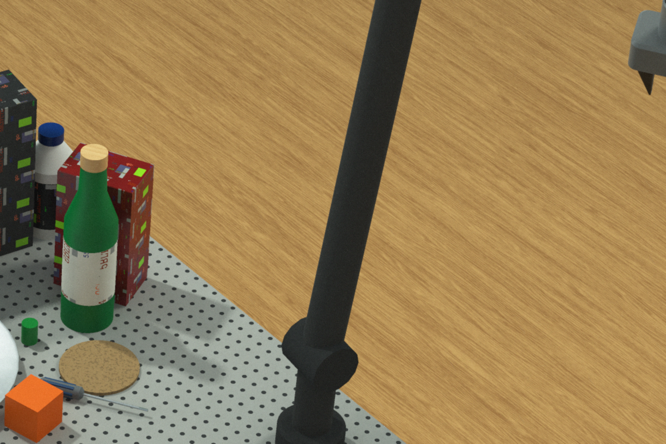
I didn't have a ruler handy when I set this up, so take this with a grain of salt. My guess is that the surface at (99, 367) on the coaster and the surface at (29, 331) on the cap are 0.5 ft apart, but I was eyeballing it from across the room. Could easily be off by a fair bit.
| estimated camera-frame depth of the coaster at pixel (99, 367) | 9.7 ft |
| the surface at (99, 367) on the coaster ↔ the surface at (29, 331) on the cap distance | 0.3 ft |
